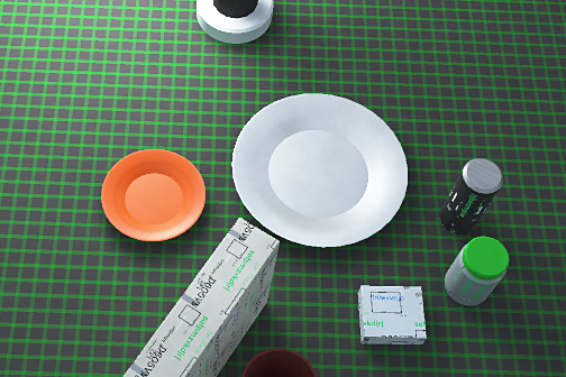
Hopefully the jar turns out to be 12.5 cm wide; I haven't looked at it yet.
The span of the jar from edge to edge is 5.9 cm.
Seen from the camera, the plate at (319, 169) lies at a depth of 134.9 cm.
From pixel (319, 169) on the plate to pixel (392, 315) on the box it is 24.8 cm.
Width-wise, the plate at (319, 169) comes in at 25.2 cm.
